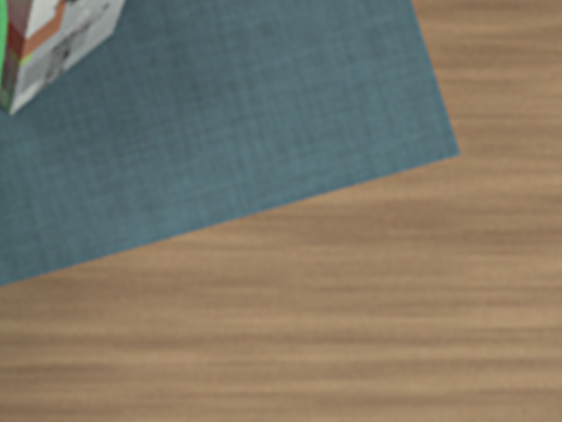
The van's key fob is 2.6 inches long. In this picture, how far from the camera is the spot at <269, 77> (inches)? 28.6
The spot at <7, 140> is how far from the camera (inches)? 28
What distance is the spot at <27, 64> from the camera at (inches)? 25.4
